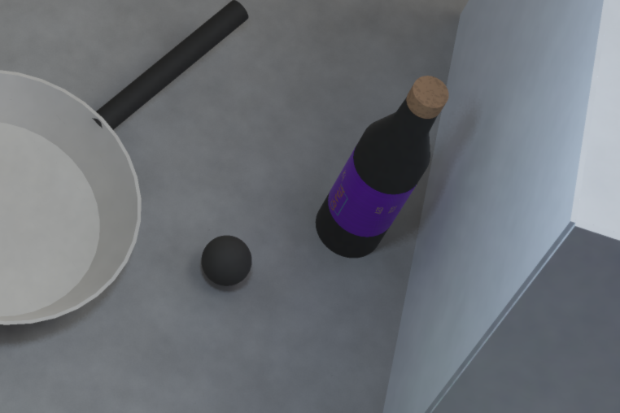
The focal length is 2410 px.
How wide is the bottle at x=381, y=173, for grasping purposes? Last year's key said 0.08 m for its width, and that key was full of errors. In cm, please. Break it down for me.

Depth ≈ 199.2 cm
Endpoints: (355, 147), (417, 184)
Size in pixels = sqrt((417 - 355)^2 + (184 - 147)^2) = 72 px
Real size = depth * size in pixels / focal length = 199.2 * 72 / 2410 = 6.0 cm
